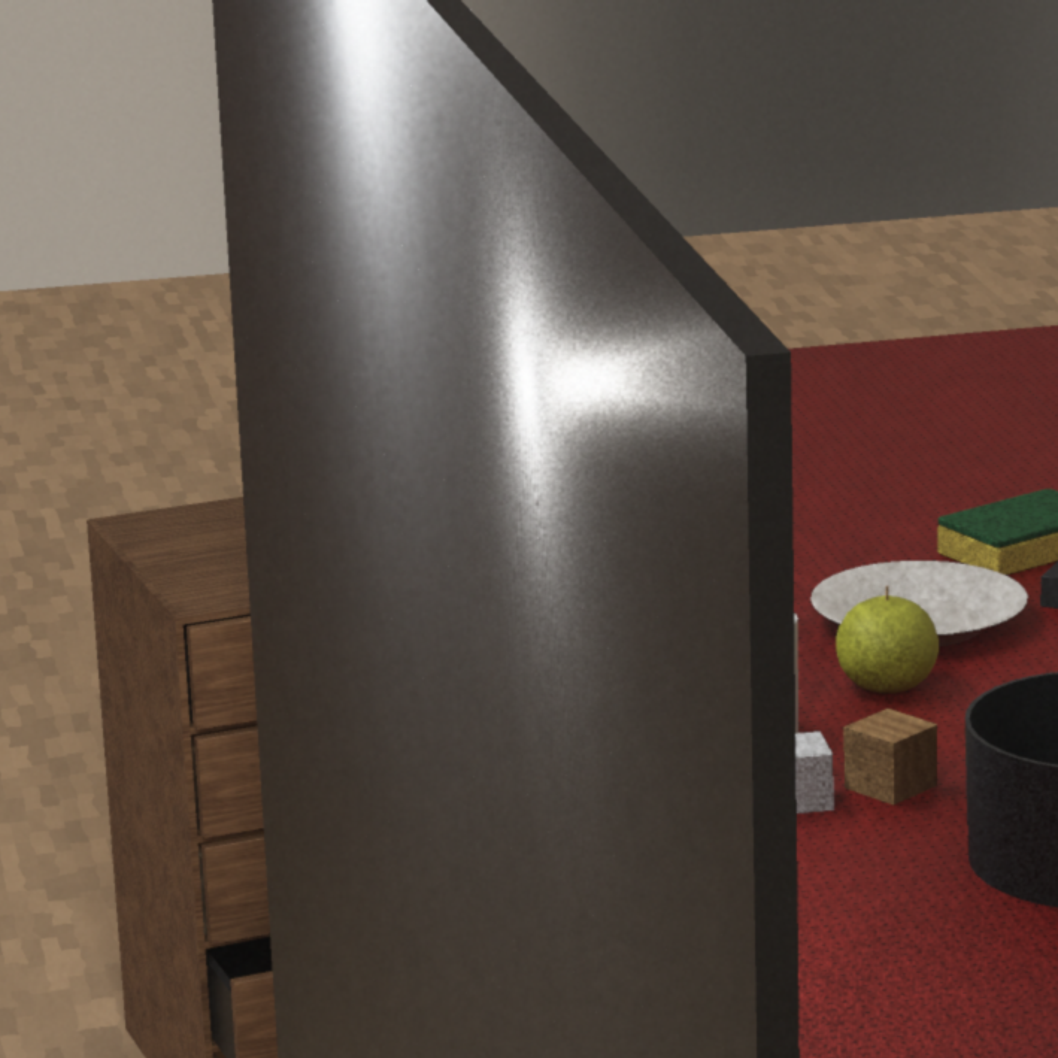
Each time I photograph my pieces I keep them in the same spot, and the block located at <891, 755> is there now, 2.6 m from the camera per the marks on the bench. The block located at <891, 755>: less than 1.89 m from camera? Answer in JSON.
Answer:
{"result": false}
